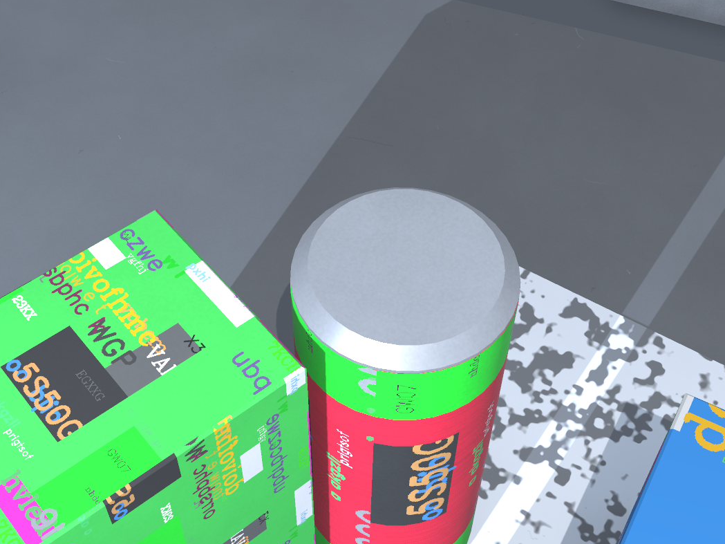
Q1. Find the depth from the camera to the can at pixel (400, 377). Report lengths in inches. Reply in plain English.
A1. Estimated at 9.8 inches.

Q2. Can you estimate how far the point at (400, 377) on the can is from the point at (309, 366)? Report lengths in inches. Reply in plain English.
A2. Around 1.1 inches, point to point.

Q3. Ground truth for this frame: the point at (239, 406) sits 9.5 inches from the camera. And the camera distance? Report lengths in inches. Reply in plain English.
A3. 9.5 inches, as you mentioned.

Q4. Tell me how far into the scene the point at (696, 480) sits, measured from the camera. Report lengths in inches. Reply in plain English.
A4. Depth: 11.6 inches.

